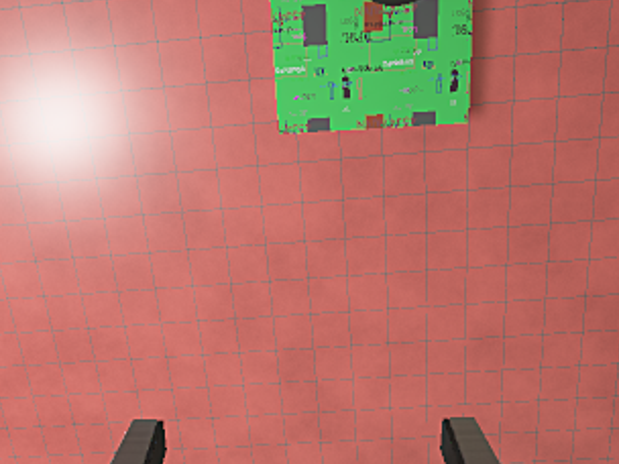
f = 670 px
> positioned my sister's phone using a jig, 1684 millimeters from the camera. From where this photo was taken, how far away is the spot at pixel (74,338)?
589 millimeters.
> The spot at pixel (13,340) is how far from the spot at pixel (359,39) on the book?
393 millimeters.
